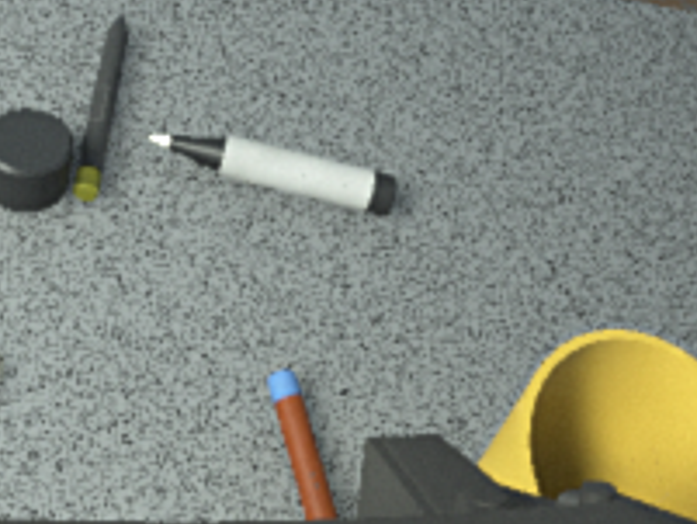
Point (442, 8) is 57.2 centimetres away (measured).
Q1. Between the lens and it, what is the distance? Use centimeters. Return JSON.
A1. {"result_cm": 57.2}

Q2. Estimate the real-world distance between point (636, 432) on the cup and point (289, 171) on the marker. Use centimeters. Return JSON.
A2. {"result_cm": 19.1}

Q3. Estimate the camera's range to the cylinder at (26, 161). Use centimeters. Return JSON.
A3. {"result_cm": 38.3}

